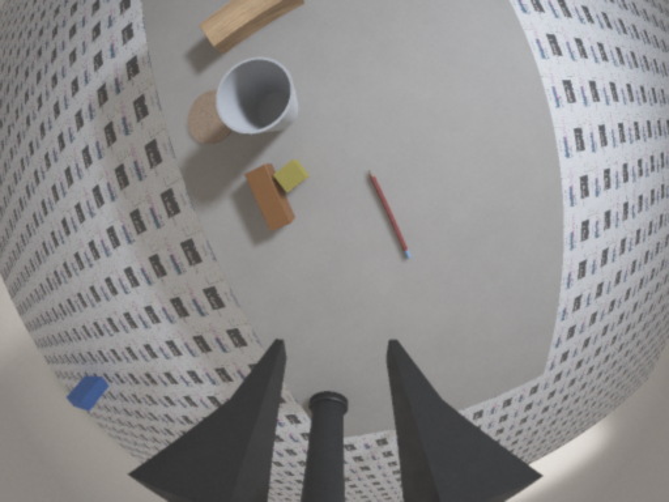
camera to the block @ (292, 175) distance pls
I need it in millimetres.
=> 331 millimeters
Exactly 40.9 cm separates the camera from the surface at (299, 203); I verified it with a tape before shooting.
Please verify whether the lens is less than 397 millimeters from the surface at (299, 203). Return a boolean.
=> false
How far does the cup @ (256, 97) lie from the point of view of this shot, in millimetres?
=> 331 millimeters
